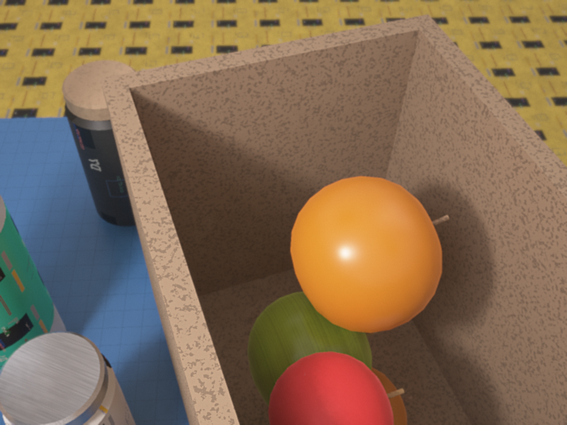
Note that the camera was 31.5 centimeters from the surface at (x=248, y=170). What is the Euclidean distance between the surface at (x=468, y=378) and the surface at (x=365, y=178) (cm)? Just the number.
14.8
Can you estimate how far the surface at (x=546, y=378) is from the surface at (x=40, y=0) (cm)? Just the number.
185.2
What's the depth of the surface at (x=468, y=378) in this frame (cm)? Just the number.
32.7
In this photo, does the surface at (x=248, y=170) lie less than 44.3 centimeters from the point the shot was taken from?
yes
